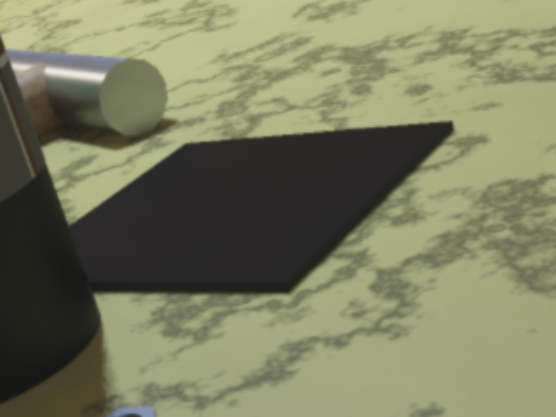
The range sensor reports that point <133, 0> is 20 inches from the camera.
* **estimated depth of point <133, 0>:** 20 inches
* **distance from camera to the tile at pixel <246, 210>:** 9.1 inches
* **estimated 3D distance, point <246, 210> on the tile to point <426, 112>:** 2.1 inches
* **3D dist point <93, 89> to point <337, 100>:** 2.4 inches
